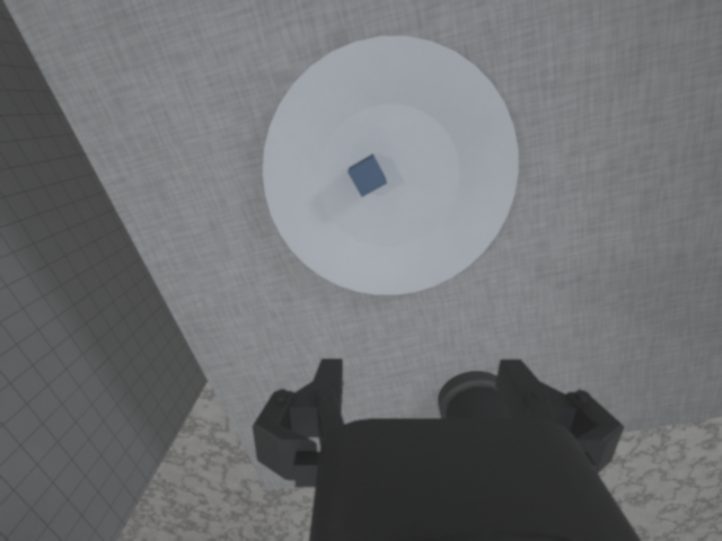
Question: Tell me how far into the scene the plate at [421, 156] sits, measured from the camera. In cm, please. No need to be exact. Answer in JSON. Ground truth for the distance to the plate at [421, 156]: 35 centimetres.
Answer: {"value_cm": 35}

